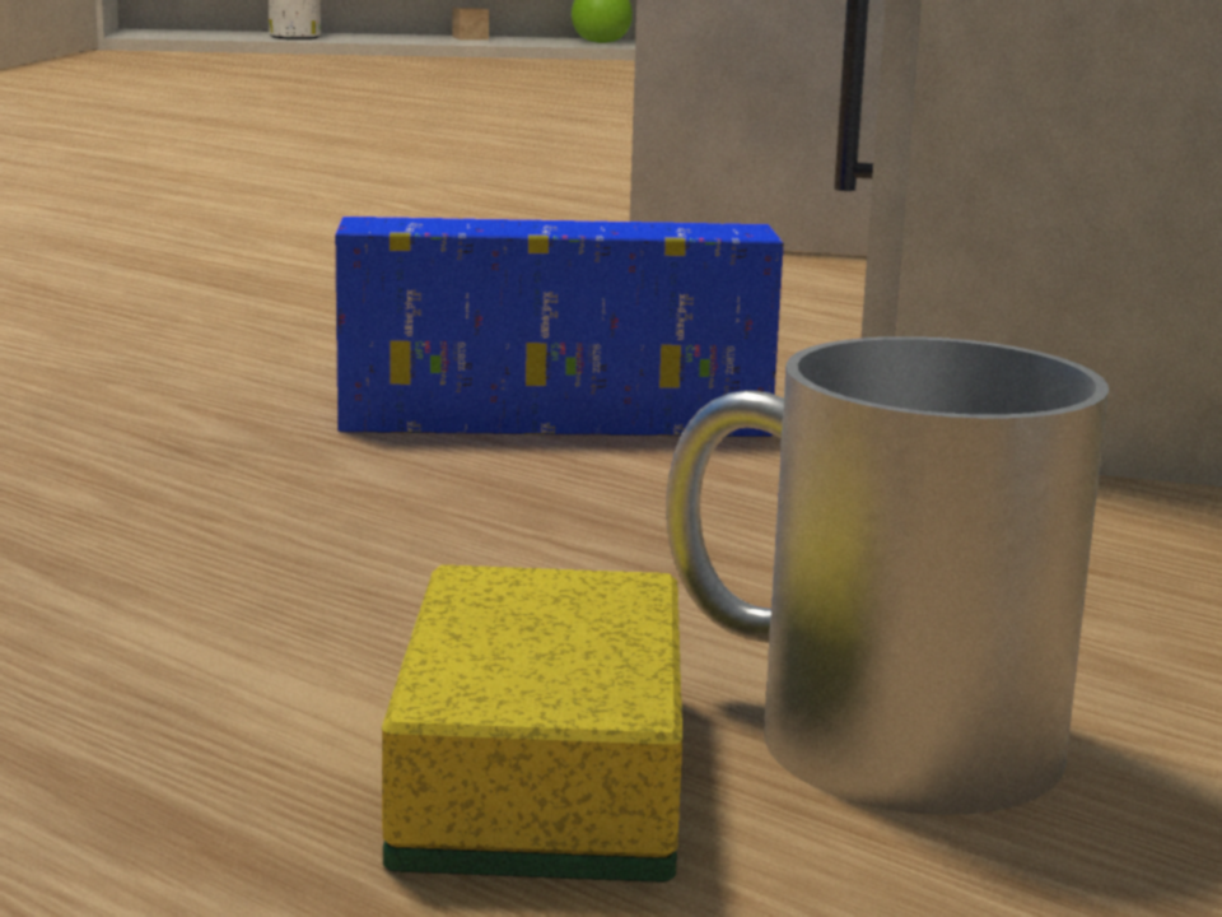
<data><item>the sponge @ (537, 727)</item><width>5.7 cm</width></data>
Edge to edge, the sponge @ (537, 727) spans 5.7 cm.
